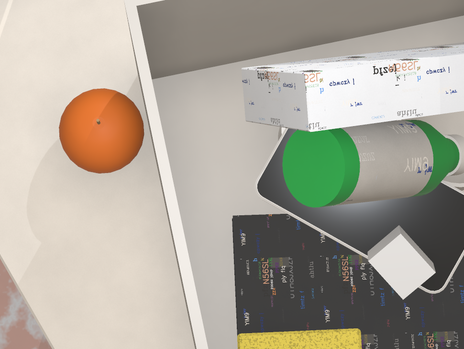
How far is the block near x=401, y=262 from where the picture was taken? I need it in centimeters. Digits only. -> 92.7
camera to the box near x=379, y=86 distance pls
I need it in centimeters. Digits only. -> 83.9
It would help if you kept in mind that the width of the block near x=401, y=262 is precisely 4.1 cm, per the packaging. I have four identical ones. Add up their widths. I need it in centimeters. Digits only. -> 16.4
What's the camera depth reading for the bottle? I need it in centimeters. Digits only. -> 84.2
